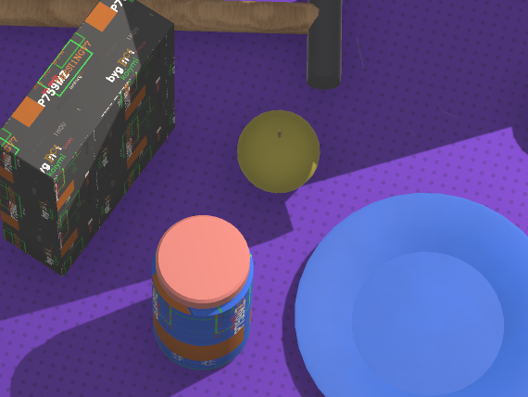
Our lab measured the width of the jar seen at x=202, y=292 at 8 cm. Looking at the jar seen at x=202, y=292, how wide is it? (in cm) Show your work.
Real size ~ 8.0 cm (given)
There's nothing to calculate: the width is 8.0 cm.
